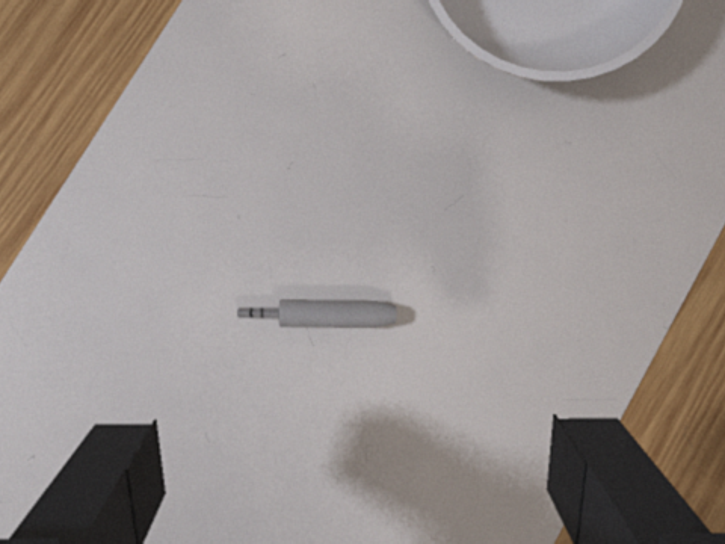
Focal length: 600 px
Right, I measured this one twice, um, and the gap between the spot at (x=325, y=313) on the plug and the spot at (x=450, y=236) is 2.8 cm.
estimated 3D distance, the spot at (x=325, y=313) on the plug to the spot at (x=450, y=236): 2.8 cm
